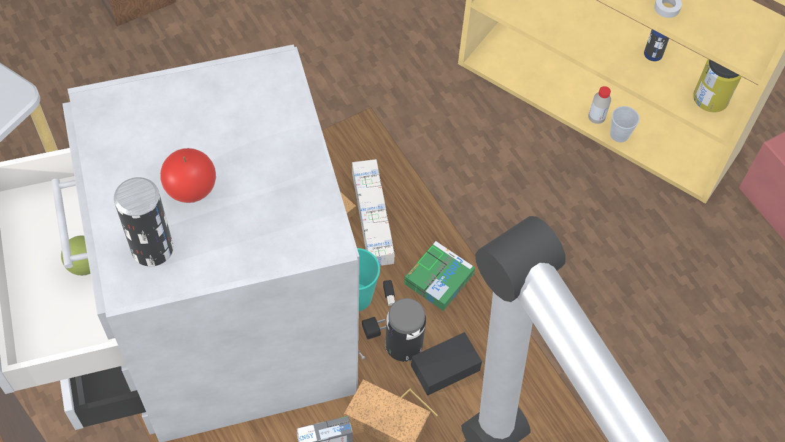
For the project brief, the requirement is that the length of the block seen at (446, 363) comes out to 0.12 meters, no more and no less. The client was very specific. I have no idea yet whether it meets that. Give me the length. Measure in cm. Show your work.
Distance ≈ 185.2 cm
Edge pixels: (417, 377), (474, 349)
Apparent size = √((474 - 417)² + (377 - 349)²) = 64 px
Focal length ≈ 1150 px
Actual size = distance · apparent size / focal length = 185.2 · 64 / 1150 = 10.3 cm
